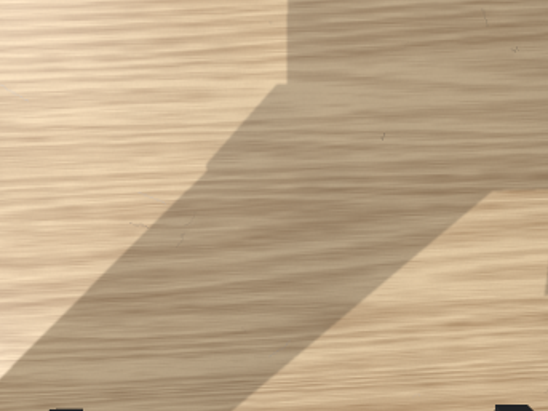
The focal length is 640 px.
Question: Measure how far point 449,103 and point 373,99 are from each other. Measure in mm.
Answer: 22 millimetres

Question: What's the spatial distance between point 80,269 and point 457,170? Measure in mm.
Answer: 114 millimetres

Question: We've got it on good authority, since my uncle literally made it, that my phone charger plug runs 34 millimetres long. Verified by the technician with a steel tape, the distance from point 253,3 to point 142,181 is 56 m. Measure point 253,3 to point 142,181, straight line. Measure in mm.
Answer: I think there's been a mix-up: it looks like 56 millimetres, not 56 m.

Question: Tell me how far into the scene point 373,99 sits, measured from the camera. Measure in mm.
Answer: 186 millimetres

